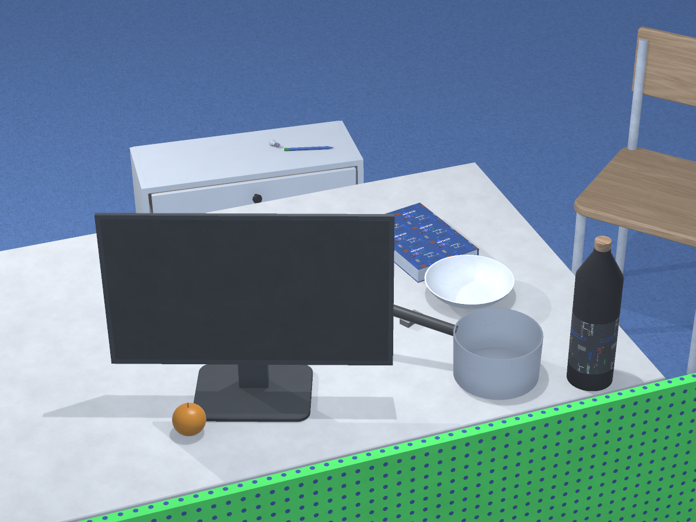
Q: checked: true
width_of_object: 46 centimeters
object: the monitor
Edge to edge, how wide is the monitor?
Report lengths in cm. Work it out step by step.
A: Actual span = 46.0 cm (as stated)
No estimate is needed, so the answer is 46.0 cm.
